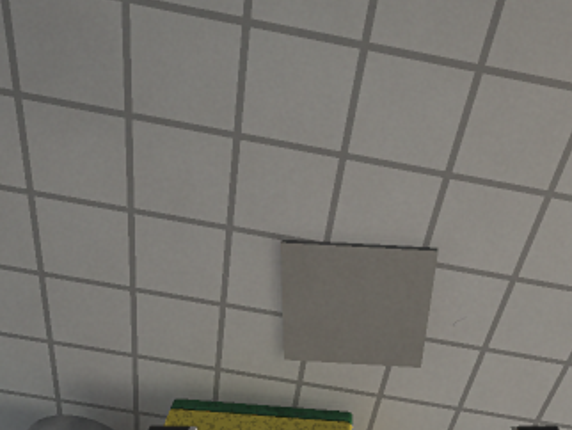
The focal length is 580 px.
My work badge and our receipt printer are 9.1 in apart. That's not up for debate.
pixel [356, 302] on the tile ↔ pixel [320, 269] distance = 0.9 in
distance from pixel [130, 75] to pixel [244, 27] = 1.7 in
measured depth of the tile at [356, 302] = 9.5 in
